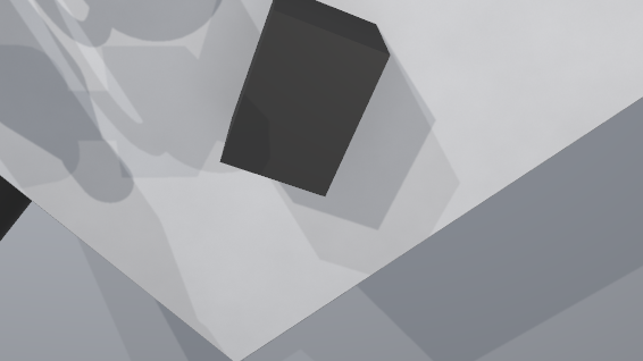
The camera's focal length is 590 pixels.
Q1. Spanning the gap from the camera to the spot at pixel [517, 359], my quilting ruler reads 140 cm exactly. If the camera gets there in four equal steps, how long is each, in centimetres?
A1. 35 cm

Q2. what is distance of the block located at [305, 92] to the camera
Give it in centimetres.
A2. 28.5 cm

